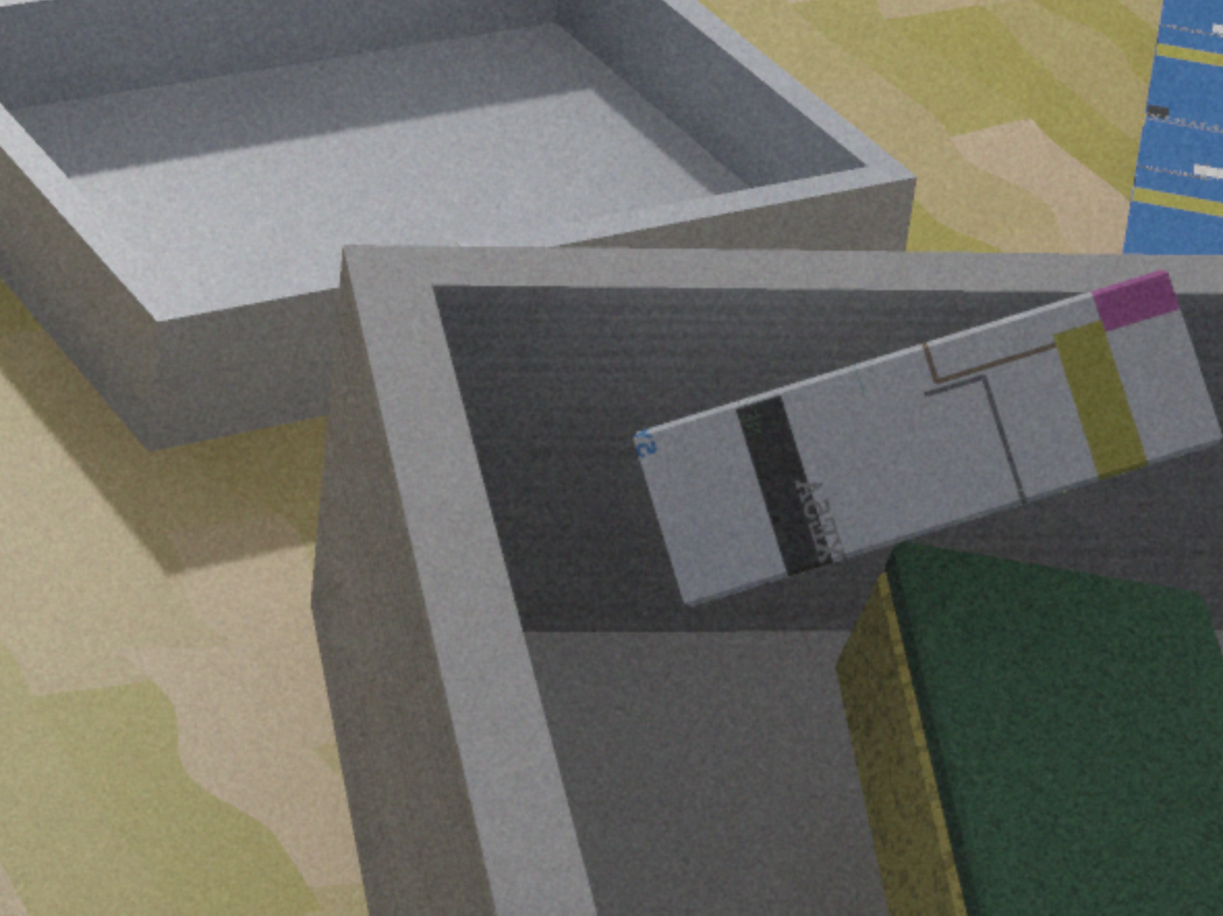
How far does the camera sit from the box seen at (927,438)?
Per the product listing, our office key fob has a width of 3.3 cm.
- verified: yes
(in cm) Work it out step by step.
Real span ~ 2.8 cm
Edges: (900, 350), (954, 524)
Span in pixels = sqrt((954 - 900)**2 + (524 - 350)**2) = 182 px
Focal length ~ 4240 px
Depth = focal length * real span / span in pixels = 4240 * 2.8 / 182 = 65.2 cm
